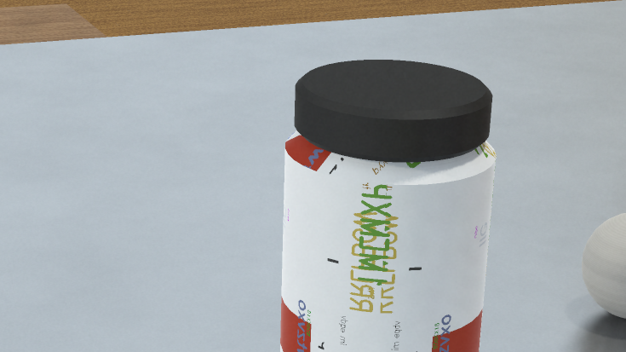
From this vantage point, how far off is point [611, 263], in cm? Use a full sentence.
The distance between the lens and point [611, 263] is 47.7 centimeters.
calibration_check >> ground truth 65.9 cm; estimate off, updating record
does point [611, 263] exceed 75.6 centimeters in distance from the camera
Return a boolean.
False
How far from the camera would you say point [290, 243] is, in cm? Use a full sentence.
The z-distance from the camera to point [290, 243] is 54.6 centimeters.
